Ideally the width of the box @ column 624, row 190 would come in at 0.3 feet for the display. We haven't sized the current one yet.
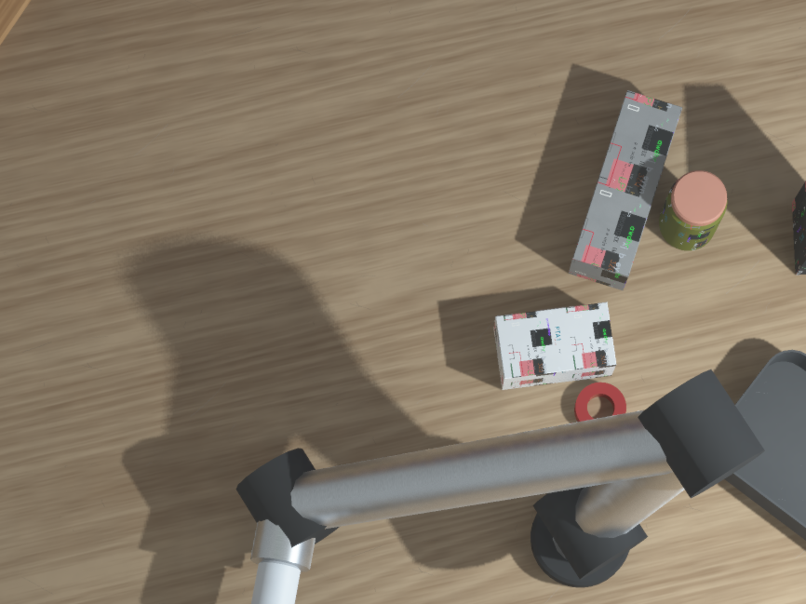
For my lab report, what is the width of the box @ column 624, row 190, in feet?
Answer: 0.2
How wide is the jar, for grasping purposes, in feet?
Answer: 0.2
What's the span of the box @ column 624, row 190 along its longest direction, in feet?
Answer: 0.7
